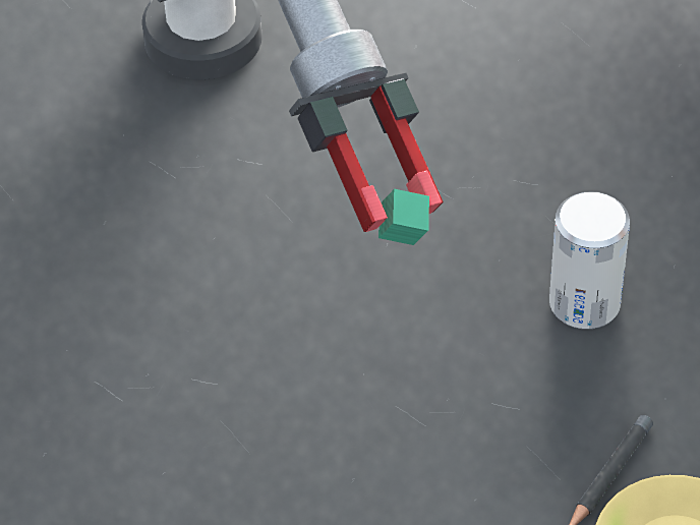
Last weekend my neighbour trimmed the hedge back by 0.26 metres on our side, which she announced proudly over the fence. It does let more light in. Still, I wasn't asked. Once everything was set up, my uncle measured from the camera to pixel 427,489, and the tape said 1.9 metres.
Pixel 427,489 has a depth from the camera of 1.9 metres.
